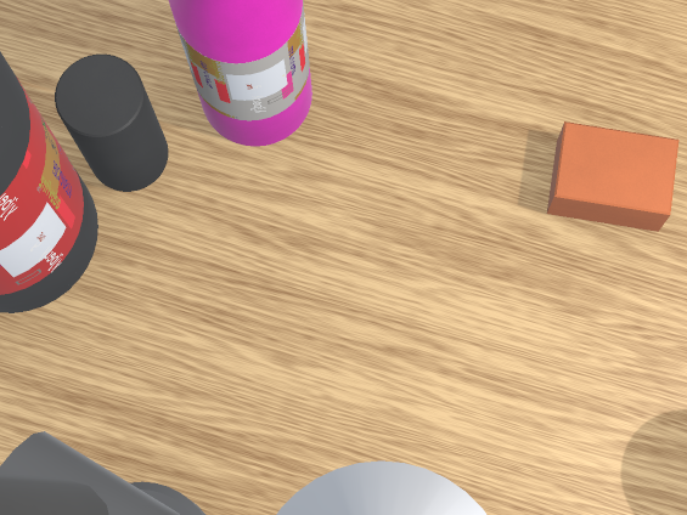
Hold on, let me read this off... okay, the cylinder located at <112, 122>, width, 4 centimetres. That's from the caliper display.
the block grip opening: 6 centimetres.
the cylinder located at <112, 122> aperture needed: 4 centimetres.
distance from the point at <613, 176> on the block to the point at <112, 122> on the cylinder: 25 centimetres.
